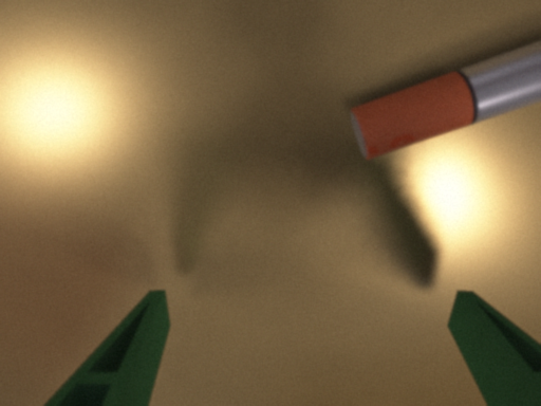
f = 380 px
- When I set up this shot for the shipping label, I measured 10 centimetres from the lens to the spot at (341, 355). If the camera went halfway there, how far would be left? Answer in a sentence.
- Going by the figure you gave, it's 5 centimetres.
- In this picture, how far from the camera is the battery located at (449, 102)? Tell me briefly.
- Depth: 6 centimetres.
